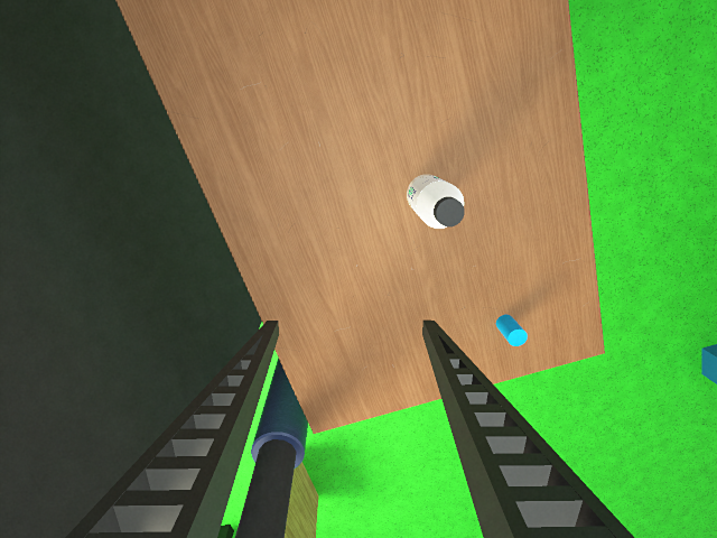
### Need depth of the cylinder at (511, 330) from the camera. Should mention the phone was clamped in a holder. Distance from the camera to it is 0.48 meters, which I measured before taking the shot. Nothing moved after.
0.48 meters.

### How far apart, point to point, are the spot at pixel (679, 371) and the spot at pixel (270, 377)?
About 1.628 meters.

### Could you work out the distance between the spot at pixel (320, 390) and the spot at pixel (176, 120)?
About 0.391 meters.

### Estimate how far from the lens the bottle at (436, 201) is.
About 0.36 meters.

